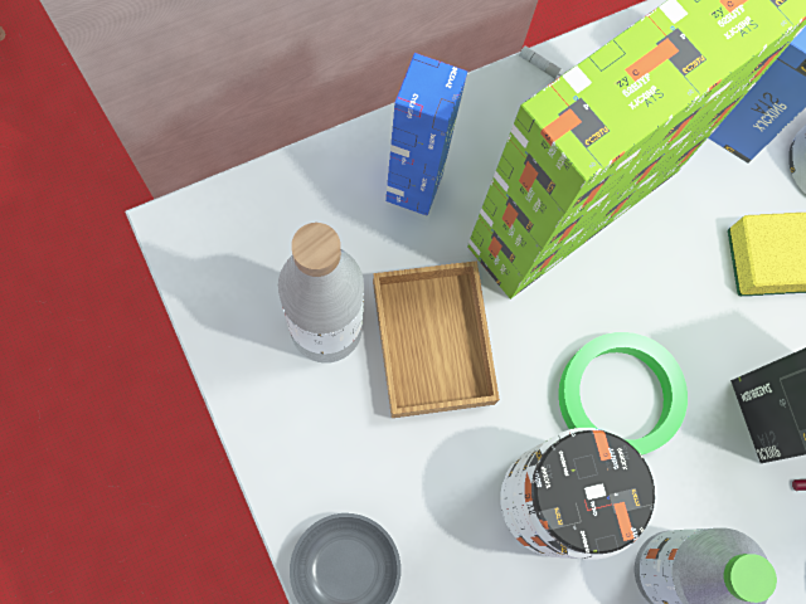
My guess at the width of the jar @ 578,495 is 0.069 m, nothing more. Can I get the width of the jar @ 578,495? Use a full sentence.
For the jar @ 578,495, the width is 0.088 m.
